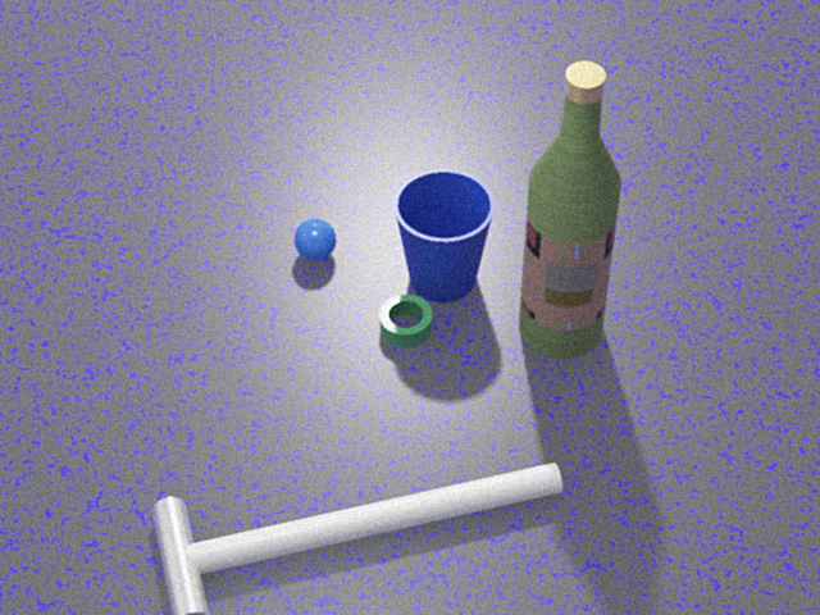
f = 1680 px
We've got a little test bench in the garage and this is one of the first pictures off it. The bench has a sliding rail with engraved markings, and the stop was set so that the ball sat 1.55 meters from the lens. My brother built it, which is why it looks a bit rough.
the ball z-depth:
1.55 meters.
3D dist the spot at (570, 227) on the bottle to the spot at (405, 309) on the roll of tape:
0.22 meters.
